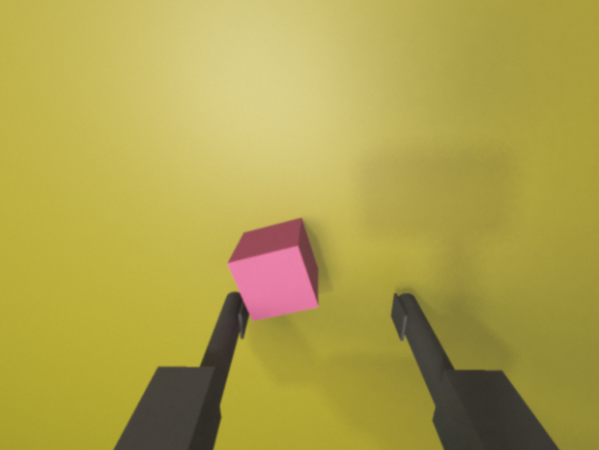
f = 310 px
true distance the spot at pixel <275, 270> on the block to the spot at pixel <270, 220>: 3.6 centimeters
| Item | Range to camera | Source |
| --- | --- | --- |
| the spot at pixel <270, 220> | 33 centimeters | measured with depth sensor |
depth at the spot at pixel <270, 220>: 33 centimeters
